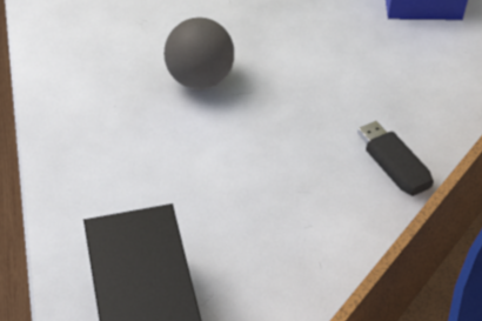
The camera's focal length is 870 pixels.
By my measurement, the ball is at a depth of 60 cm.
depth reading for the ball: 60 cm
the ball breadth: 4.9 cm
